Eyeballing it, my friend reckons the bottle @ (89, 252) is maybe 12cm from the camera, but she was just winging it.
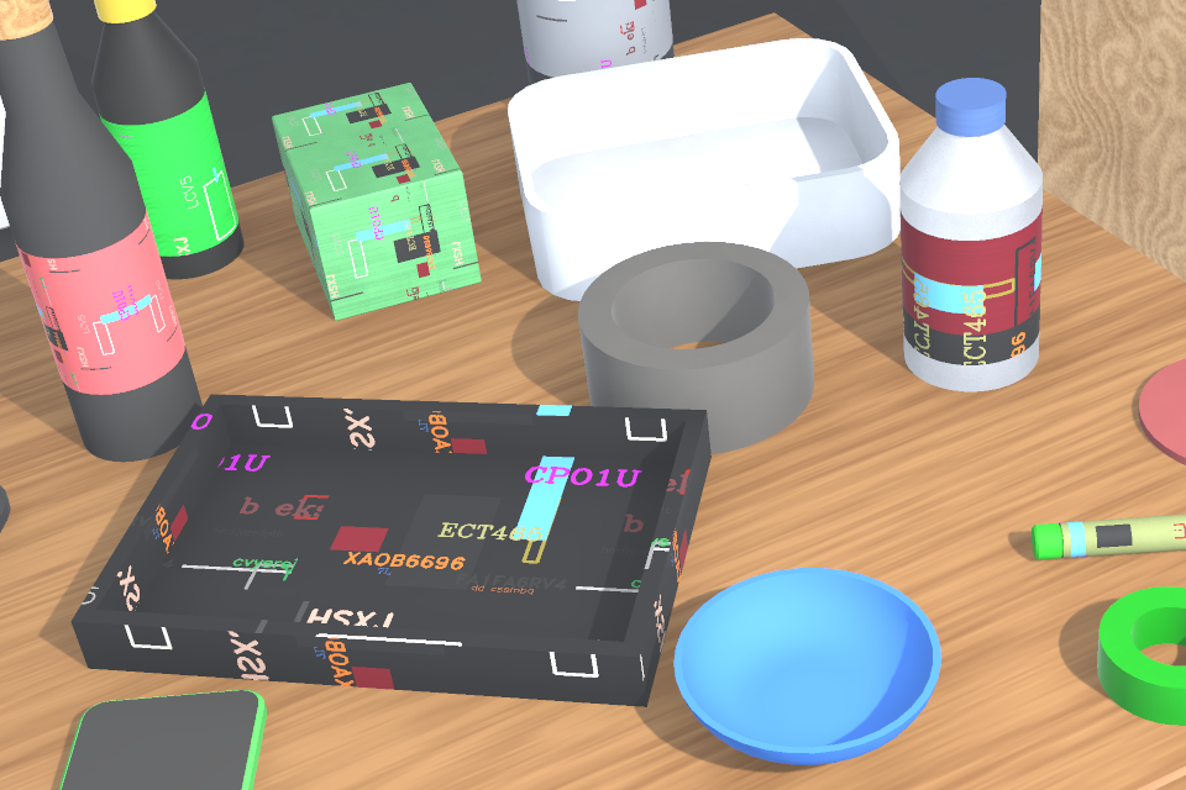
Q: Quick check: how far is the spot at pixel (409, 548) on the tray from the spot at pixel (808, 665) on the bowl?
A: I'd say 19cm.
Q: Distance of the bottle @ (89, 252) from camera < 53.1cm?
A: No.
